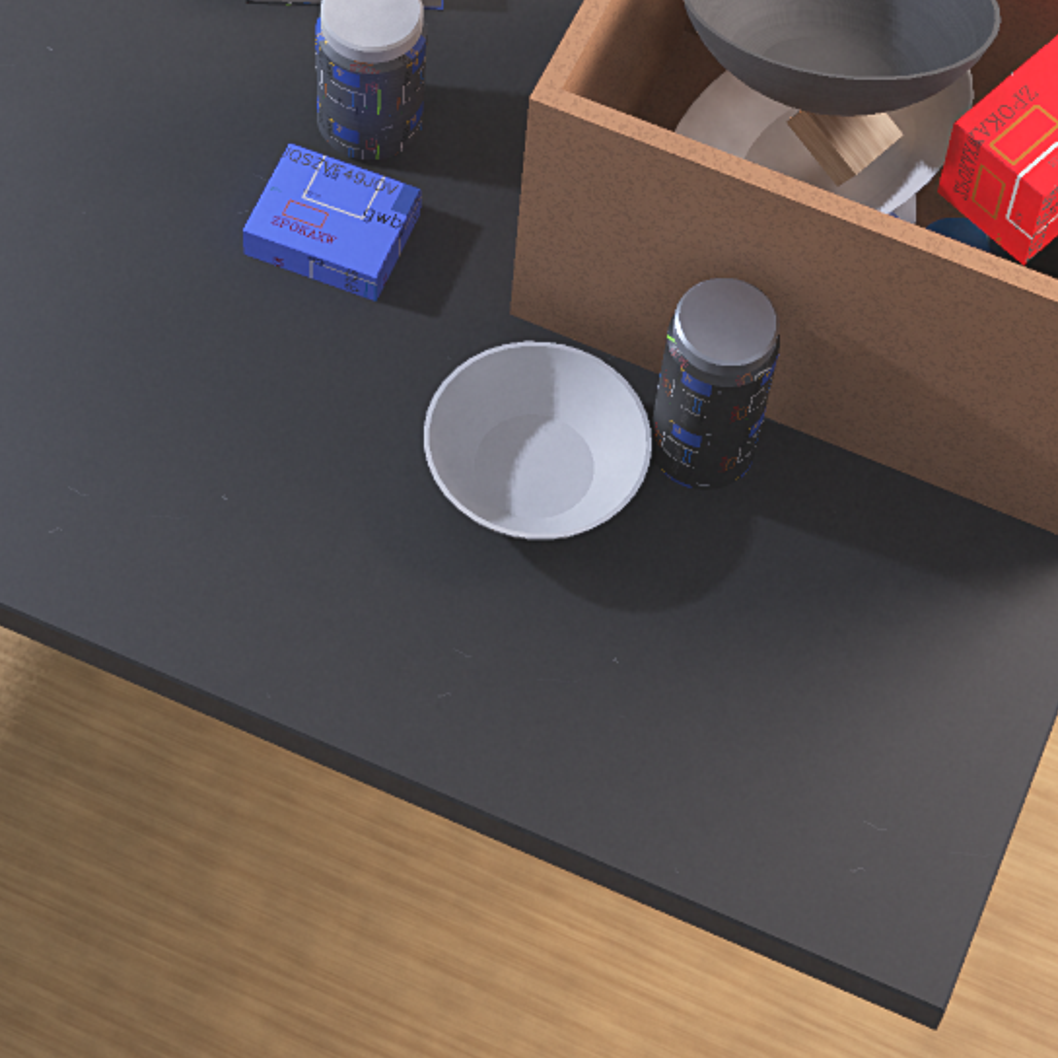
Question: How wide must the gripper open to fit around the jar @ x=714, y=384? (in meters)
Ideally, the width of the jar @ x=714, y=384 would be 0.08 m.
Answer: approx. 0.06 m

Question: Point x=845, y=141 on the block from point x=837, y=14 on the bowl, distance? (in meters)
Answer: approx. 0.09 m

